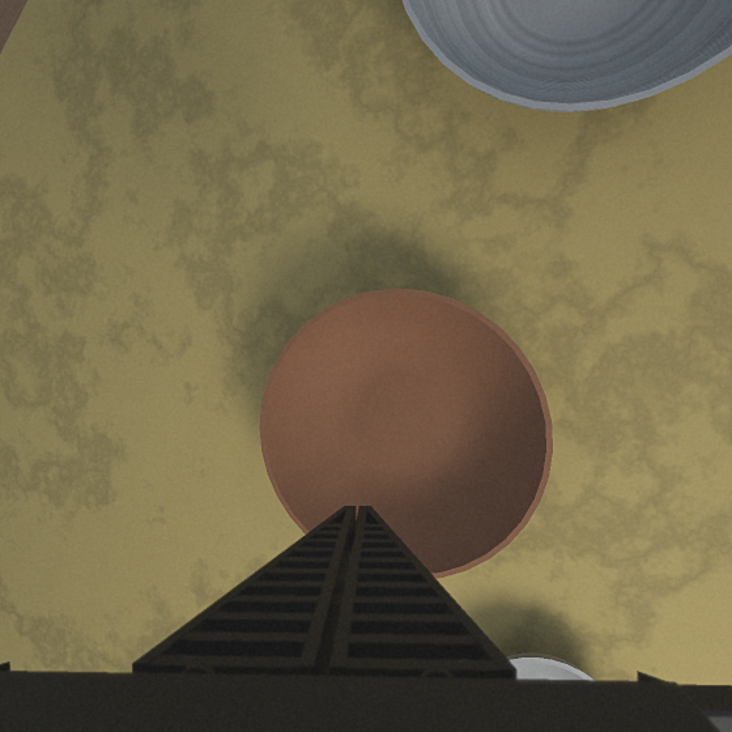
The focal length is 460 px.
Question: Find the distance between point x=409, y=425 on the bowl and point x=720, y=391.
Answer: Around 6.5 inches

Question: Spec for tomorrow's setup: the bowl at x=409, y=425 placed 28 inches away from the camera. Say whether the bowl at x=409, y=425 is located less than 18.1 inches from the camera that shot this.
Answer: Yes

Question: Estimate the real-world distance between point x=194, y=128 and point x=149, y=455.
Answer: Around 8.9 inches

